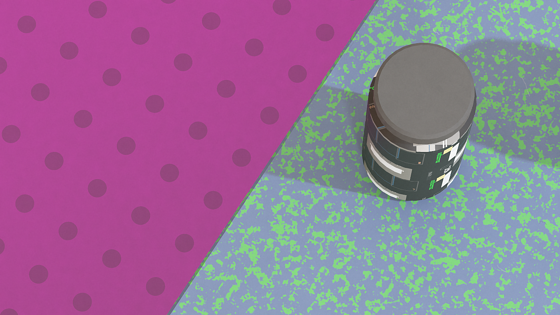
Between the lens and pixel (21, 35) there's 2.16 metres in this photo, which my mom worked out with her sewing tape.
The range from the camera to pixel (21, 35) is 2.16 metres.
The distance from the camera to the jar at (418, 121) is 1.33 metres.
